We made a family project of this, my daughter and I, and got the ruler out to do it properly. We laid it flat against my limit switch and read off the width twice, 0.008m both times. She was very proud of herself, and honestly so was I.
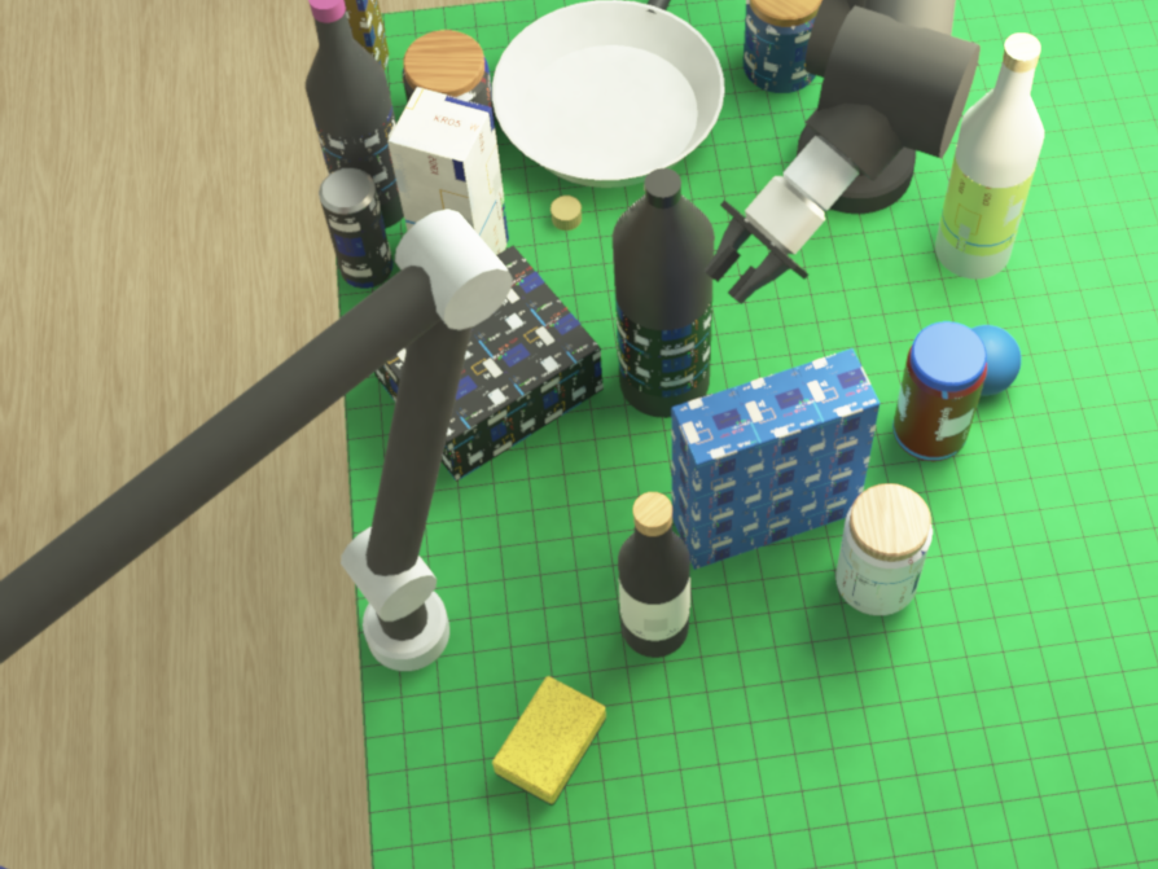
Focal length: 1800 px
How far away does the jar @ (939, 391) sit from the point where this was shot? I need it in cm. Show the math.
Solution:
Real size ≈ 6.8 cm
Edges: (901, 382), (977, 401)
Apparent size = √((977 − 901)² + (401 − 382)²) = 78 px
Depth = focal length × real size / apparent size = 1800 × 6.8 / 78 = 156.9 cm
